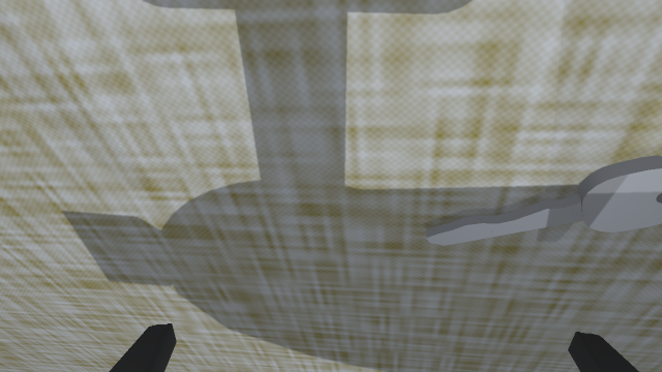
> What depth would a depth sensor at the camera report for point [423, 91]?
7.3 centimetres
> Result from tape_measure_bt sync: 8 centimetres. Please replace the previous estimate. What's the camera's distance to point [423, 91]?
8 centimetres
